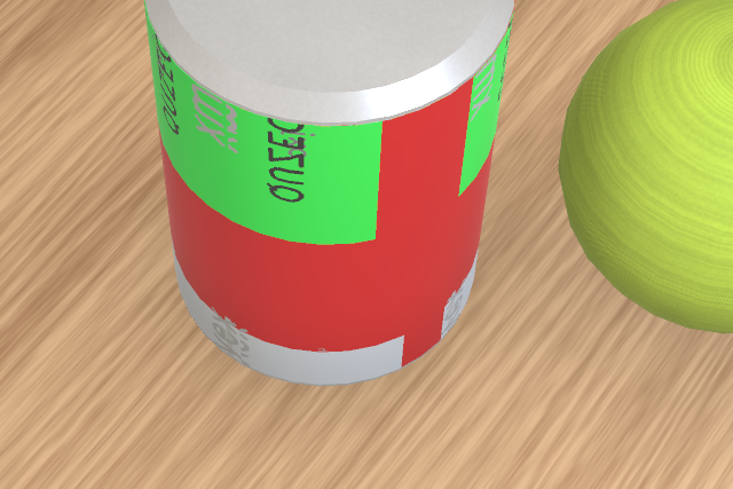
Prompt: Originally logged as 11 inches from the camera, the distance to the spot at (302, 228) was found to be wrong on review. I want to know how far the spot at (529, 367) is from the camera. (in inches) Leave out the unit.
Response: 16.5

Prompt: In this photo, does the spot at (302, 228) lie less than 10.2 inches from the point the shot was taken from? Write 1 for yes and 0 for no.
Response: 0

